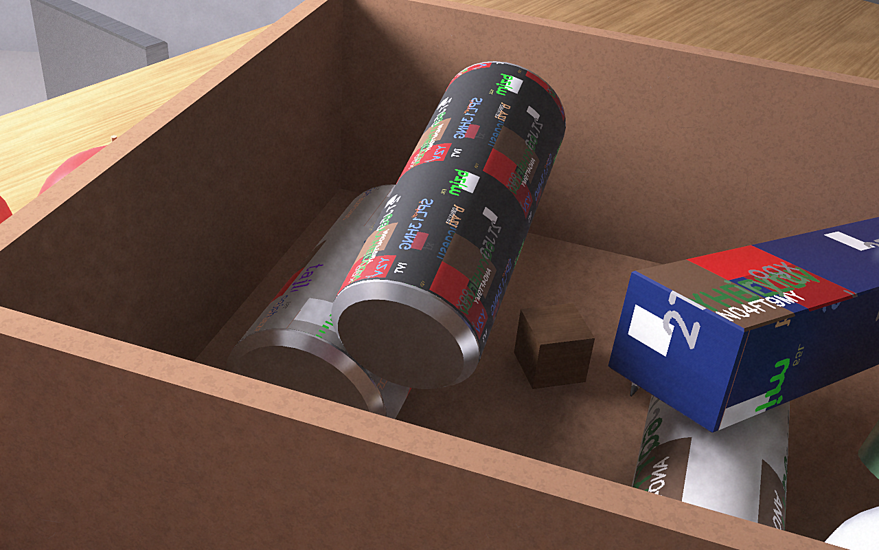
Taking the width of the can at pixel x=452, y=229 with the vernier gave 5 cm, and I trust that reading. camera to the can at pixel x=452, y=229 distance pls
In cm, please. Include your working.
True size ≈ 5.0 cm (as stated)
Endpoints: (393, 190), (518, 257)
Apparent size = √((518 - 393)² + (257 - 190)²) = 142 px
Focal length ≈ 970 px
Distance = focal length · true size / apparent size = 970 · 5.0 / 142 = 34.2 cm
